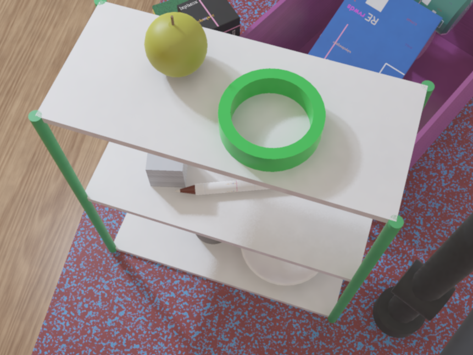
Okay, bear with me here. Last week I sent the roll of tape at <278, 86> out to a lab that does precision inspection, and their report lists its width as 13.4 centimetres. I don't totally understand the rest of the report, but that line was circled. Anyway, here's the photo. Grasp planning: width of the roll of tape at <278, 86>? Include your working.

True size = 13.4 cm (from the question)
So the width is 13.4 cm.
